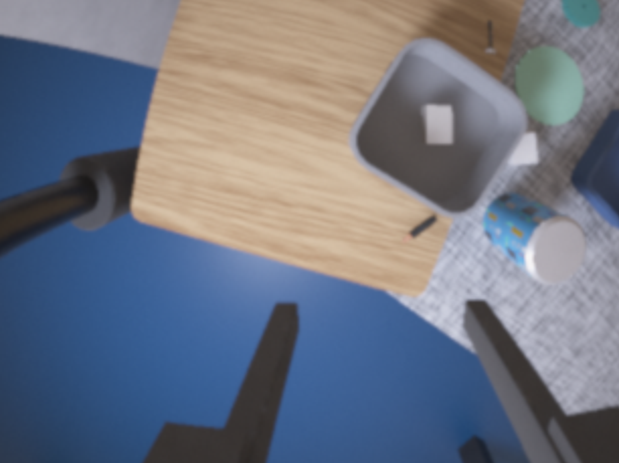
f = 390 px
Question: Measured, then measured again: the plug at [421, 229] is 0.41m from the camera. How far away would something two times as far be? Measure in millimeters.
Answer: 820 mm.

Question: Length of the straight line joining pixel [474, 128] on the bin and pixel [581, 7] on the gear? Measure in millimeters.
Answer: 211 mm.

